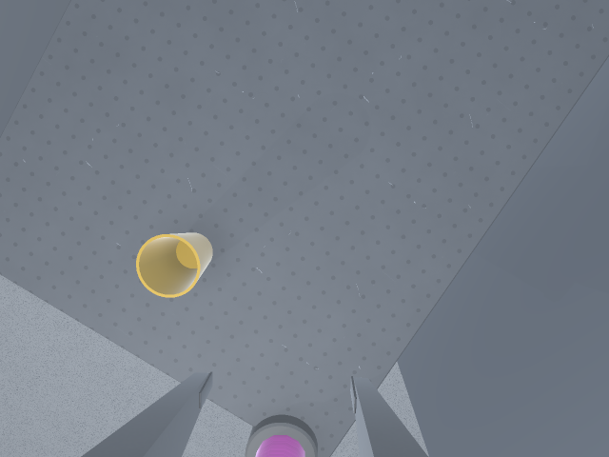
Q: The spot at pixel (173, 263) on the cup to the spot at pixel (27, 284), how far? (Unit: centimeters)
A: 19.3
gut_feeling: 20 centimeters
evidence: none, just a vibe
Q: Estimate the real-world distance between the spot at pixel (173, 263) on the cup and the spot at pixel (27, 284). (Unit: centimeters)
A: 19.3
